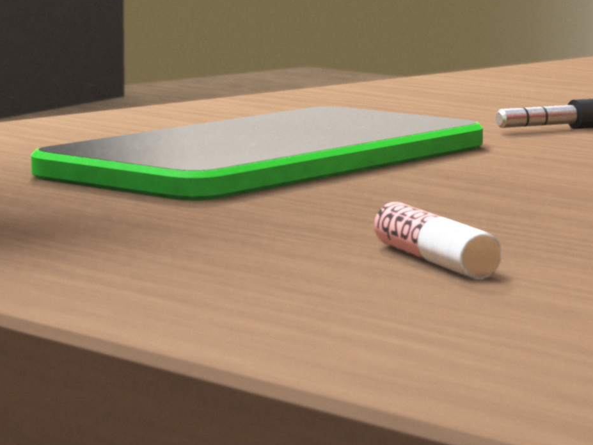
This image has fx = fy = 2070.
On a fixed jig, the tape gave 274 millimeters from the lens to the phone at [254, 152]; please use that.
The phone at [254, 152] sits 274 millimeters from the camera.
